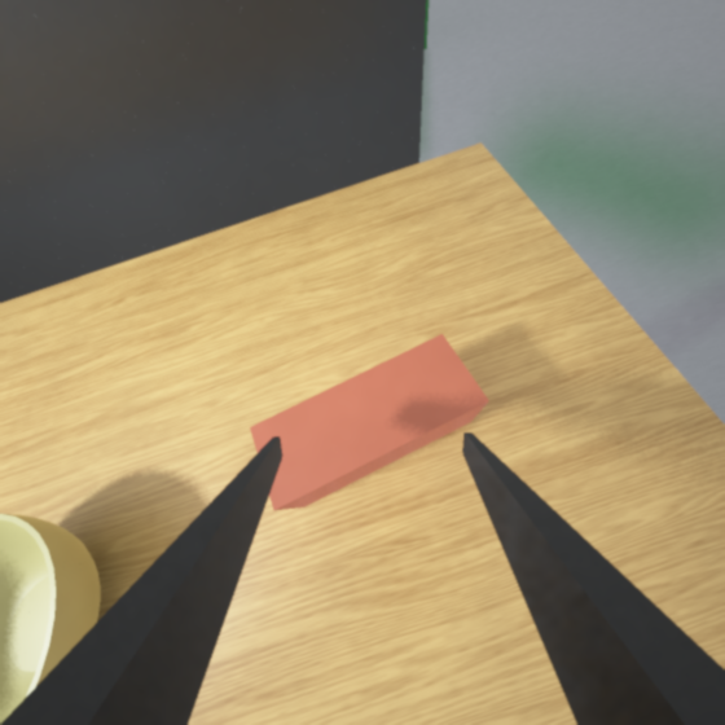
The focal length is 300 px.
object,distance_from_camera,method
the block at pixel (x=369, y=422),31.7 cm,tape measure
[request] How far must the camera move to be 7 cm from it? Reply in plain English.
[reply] That comes to 24.7 cm.
